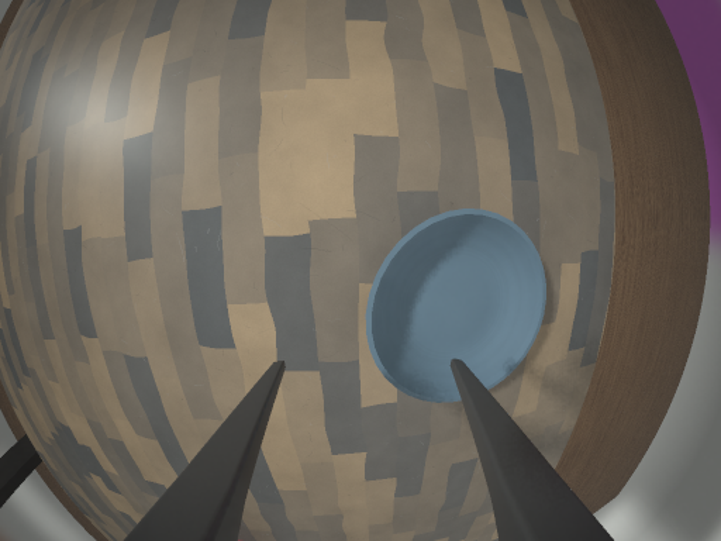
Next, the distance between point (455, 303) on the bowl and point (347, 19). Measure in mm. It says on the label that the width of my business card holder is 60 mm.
Approximately 198mm
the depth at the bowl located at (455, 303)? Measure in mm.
Approximately 165mm
